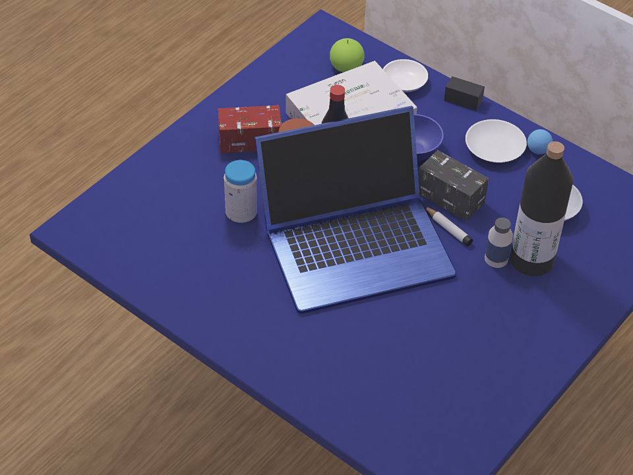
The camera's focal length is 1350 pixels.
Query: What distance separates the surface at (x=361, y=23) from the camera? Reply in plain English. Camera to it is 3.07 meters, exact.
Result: 3.07 meters from the camera.
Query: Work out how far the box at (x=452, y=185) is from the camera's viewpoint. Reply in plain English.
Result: It's 2.02 meters away.
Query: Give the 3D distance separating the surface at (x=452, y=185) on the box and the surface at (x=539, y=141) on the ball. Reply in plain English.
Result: Straight line: 0.19 meters.
